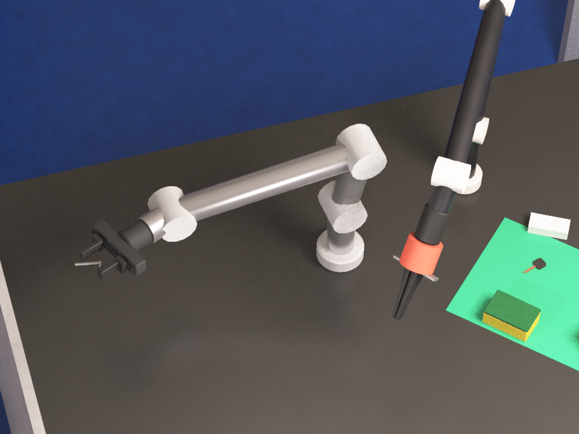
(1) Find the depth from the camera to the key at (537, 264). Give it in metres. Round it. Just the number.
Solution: 4.1
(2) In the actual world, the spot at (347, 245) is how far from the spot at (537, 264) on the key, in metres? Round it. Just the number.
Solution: 0.4
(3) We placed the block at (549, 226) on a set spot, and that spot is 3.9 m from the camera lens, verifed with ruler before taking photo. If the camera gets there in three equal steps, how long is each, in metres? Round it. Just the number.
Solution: 1.3
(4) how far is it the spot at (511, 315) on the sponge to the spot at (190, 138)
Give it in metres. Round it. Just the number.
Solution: 1.5
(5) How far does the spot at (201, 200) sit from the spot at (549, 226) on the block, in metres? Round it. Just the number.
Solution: 0.7
